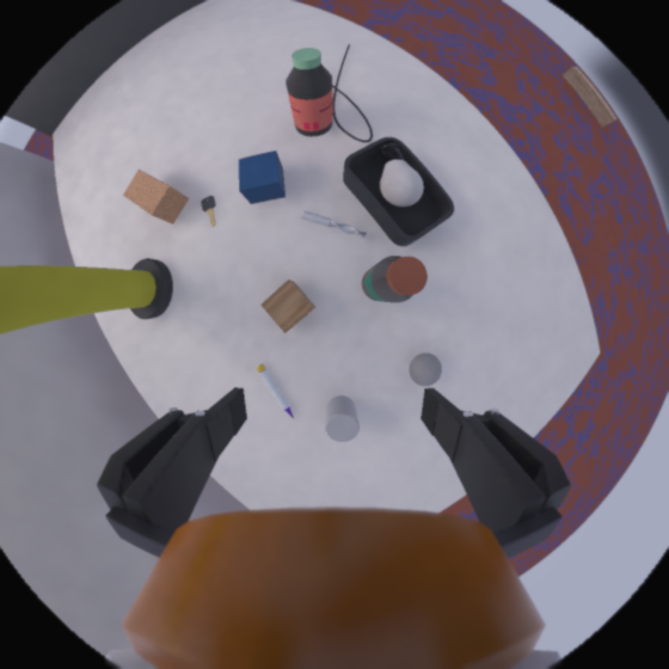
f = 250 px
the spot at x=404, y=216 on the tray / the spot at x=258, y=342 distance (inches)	9.8
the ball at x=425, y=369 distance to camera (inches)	10.8
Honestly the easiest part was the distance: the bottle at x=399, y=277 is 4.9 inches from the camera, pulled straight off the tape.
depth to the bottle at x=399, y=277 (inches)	4.9
